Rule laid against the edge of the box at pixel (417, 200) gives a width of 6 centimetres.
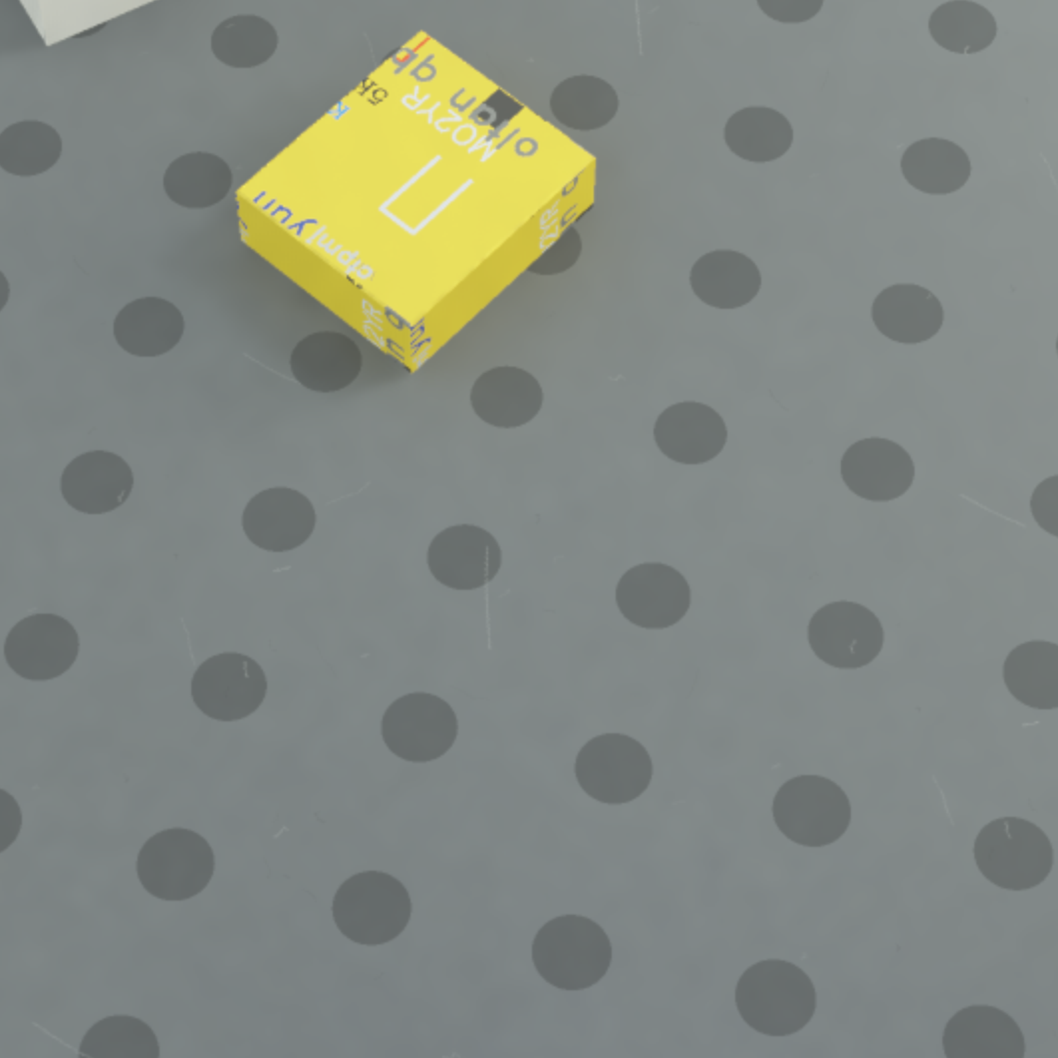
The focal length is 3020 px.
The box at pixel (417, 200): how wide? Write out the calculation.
Physical size = 6.0 cm (from the question)
No estimate is needed, so the answer is 6.0 cm.
